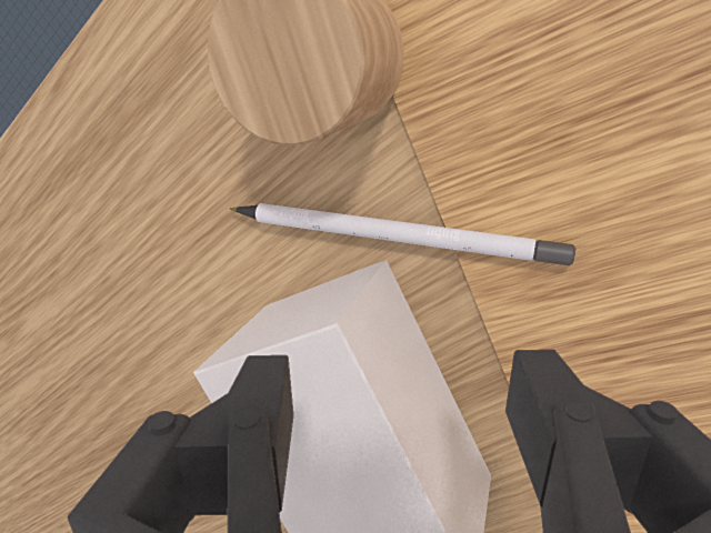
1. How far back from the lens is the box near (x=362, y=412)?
18 centimeters
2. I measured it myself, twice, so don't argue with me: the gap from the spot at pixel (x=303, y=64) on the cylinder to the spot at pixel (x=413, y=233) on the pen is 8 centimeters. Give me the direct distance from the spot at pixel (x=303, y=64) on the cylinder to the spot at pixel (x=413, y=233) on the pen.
8 centimeters
